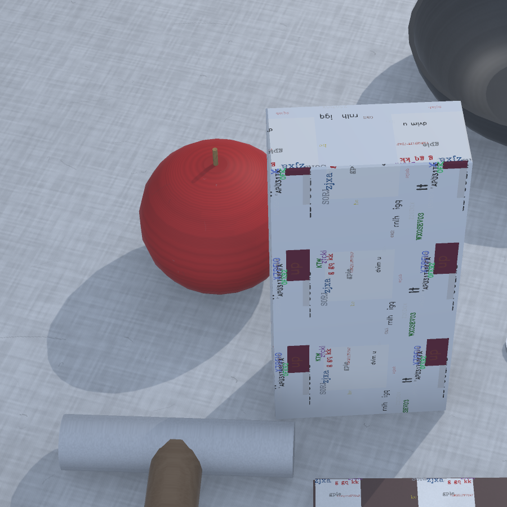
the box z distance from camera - 27.3 in
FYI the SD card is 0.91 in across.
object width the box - 3.4 in
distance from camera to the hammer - 28.8 in
